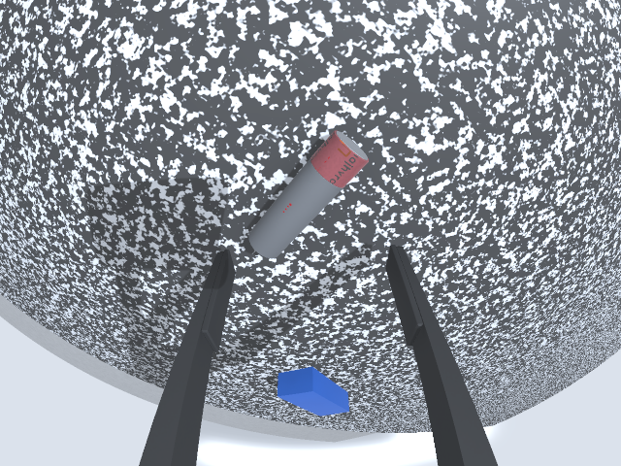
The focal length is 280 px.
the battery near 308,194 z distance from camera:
8.4 centimetres
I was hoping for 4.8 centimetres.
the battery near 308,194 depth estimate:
8.4 centimetres
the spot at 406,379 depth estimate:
22.2 centimetres
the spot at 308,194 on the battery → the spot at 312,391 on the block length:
15.7 centimetres
